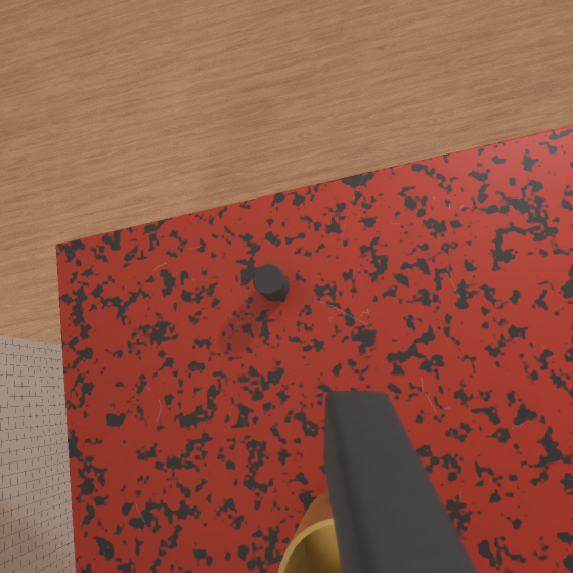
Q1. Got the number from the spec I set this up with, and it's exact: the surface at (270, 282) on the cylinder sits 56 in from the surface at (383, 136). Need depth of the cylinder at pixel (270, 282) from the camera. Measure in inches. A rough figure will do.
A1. 18 in

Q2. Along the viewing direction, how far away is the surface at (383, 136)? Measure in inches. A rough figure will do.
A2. 68 in

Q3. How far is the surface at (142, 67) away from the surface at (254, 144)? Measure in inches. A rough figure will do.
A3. 24 in

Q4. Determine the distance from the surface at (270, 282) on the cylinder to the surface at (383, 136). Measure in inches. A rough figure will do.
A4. 56 in

